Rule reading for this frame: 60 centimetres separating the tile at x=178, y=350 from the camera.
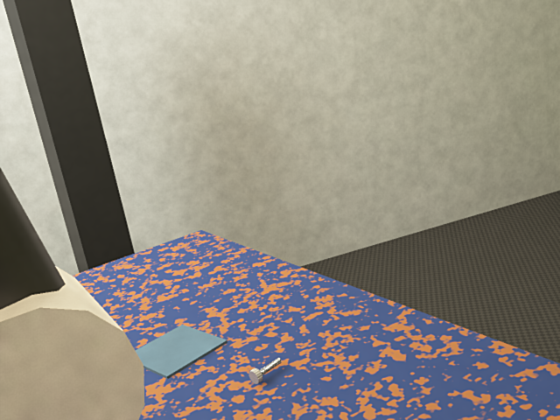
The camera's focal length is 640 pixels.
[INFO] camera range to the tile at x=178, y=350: 60 centimetres
